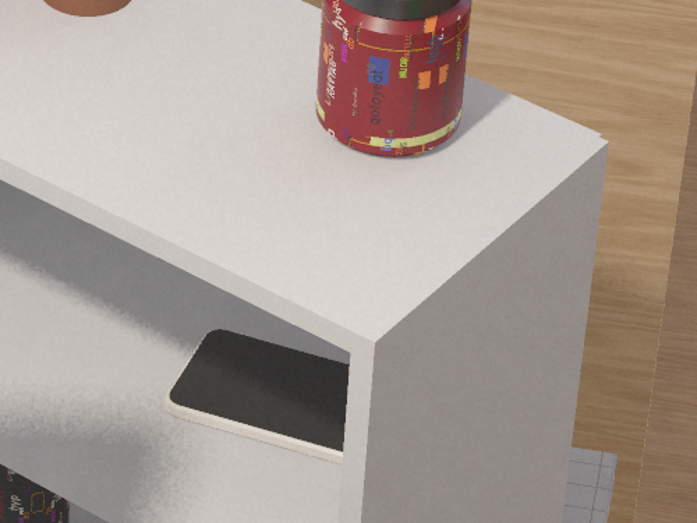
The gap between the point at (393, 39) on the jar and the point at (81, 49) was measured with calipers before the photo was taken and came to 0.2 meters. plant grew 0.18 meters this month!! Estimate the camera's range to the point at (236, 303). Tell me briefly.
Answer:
Depth: 2.16 meters.
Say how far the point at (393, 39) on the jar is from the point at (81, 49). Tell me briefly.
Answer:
I get 0.2 meters.
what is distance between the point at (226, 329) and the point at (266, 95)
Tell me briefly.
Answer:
0.2 meters
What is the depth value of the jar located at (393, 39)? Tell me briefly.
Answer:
1.89 meters from the camera.
